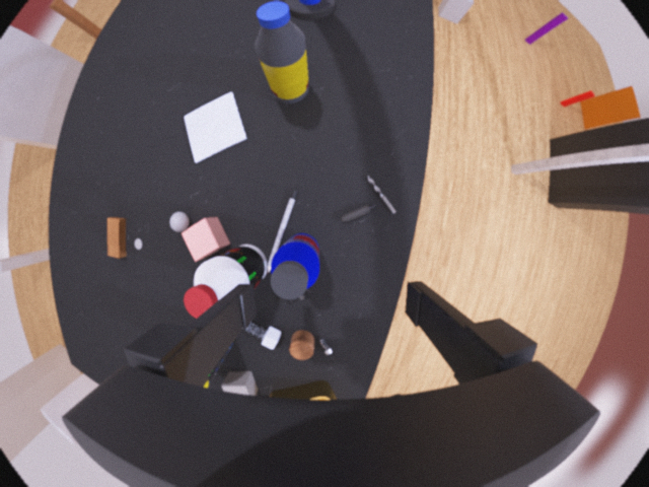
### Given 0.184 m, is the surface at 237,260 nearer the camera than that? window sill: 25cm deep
No.

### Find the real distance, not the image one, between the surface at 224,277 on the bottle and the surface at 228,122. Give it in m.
0.241 m.

